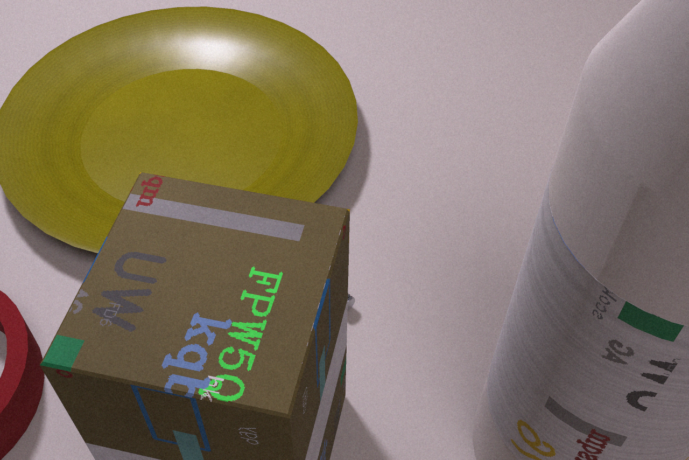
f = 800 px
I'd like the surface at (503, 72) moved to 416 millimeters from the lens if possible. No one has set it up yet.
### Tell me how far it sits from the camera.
474 millimeters

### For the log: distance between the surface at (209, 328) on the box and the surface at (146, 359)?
18 millimeters

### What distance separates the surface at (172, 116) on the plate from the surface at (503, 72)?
195 millimeters

